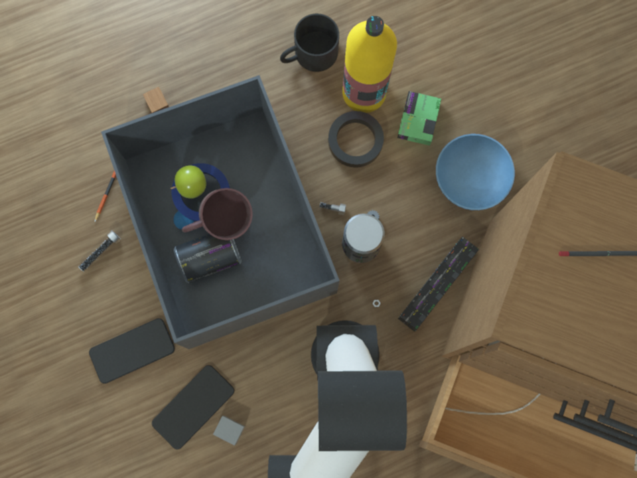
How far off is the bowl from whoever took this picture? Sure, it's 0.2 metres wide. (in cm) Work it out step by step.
Physical size = 20.0 cm, as given
Endpoints: (436, 172), (513, 172)
Size in the image = 513 - 436 = 77 px
Focal length ≈ 860 px
Distance from the camera = focal length · physical size / size in the image = 860 · 20.0 / 77 = 223.4 cm
